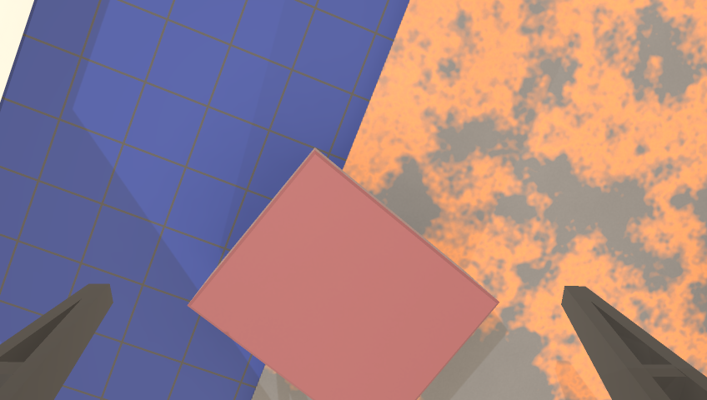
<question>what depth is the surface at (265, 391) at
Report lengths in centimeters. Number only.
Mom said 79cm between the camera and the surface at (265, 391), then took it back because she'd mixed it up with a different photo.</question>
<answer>19.3</answer>
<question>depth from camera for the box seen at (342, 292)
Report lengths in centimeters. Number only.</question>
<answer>15.3</answer>
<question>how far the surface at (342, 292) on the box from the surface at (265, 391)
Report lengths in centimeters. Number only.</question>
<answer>6.3</answer>
